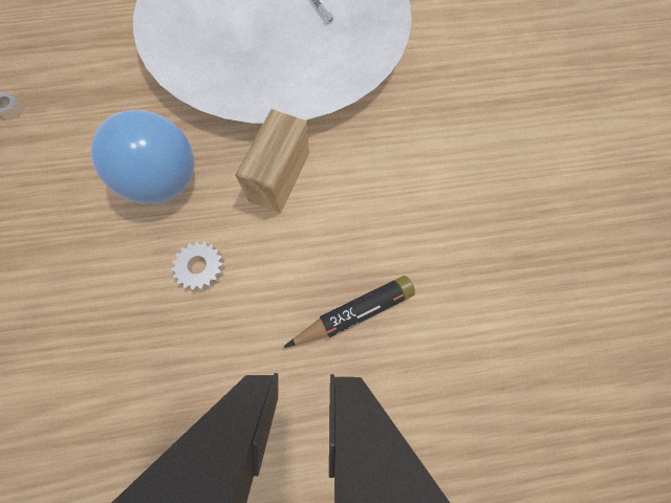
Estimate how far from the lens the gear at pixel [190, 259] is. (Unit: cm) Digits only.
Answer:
22
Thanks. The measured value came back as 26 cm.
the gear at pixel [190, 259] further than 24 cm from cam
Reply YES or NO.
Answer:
YES.
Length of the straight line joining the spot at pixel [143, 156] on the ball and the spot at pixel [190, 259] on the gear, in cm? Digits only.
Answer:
8
